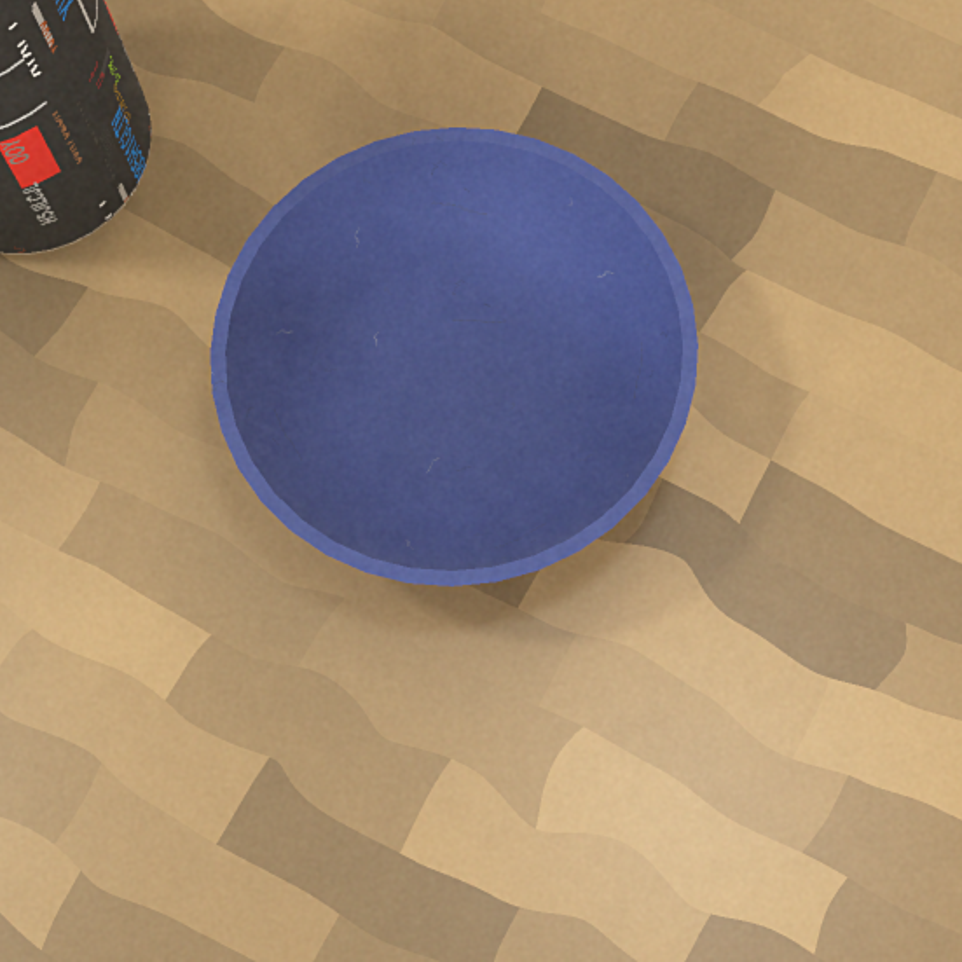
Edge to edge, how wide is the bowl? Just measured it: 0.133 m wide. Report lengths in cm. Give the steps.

Actual span ~ 13.3 cm (given)
Answer: 13.3 cm
